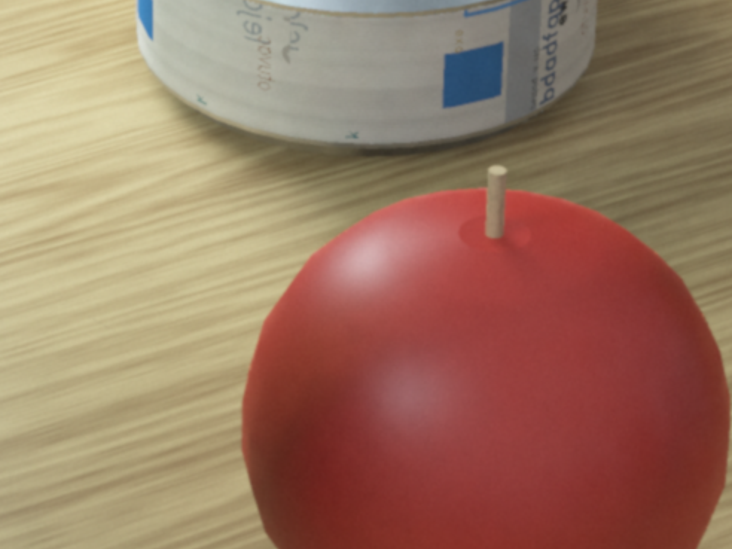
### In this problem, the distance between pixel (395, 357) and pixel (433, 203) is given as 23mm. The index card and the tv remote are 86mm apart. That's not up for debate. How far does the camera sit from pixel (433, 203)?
Around 381mm.

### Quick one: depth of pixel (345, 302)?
Around 370mm.

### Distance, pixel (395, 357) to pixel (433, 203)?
23mm.

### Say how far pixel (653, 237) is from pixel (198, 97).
Around 63mm.

